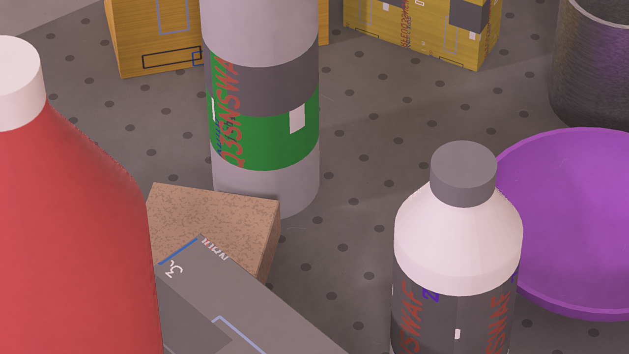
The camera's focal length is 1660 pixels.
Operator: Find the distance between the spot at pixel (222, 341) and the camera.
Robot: It's about 77.6 centimeters away.
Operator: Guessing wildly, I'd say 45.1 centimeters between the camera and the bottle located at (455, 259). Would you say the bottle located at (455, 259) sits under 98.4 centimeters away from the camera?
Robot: yes
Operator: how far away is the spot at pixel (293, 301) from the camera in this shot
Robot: 87.8 centimeters, roughly.
